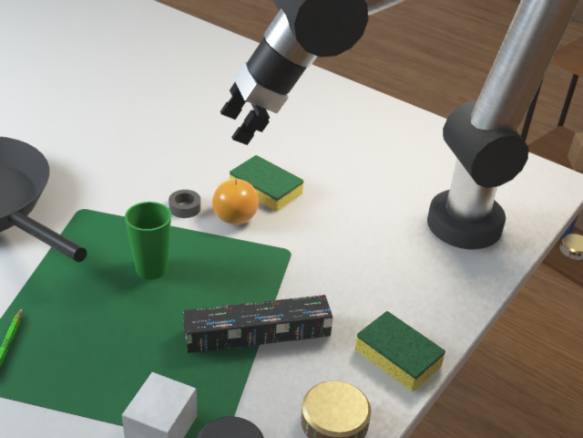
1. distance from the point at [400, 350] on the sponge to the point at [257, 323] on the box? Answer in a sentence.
Measured in 3D, the distance from the point at [400, 350] on the sponge to the point at [257, 323] on the box is 19.3 centimeters.
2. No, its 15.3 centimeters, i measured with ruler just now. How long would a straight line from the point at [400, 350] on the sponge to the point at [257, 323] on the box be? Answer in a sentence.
In the real scene, the point at [400, 350] on the sponge and the point at [257, 323] on the box are separated by 15.3 centimeters, point to point.
